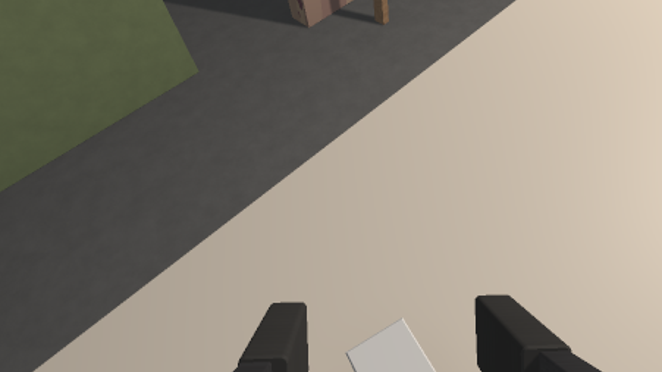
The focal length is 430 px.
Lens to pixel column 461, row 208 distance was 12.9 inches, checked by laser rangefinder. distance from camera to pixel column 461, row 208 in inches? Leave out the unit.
12.9
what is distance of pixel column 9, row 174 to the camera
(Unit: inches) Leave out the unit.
60.1
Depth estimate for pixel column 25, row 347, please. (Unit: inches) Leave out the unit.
47.6
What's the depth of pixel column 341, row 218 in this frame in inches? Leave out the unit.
13.4
